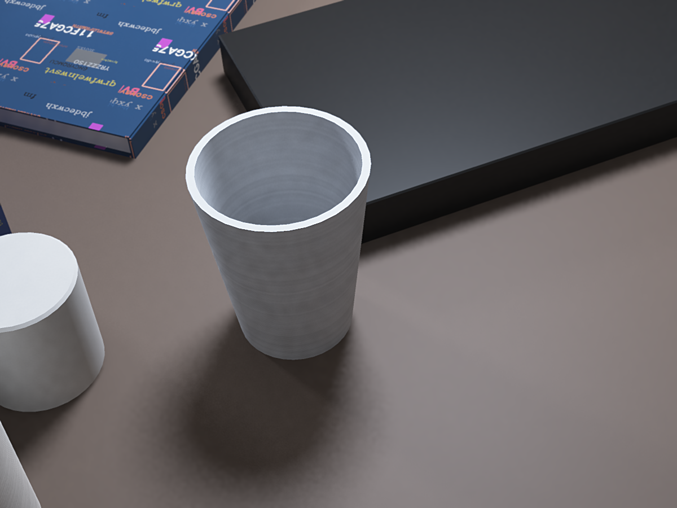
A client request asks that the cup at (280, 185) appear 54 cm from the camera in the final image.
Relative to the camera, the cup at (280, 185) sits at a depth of 43.7 cm.
